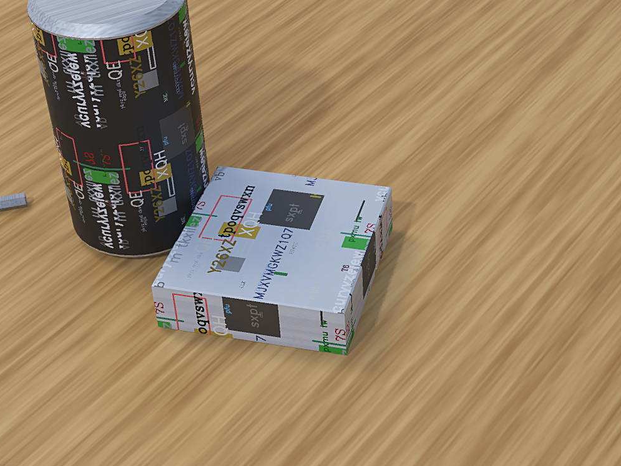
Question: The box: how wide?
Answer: Somewhere near 8.8 centimeters.

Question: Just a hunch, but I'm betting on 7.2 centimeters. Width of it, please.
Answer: 8.8 centimeters or so.

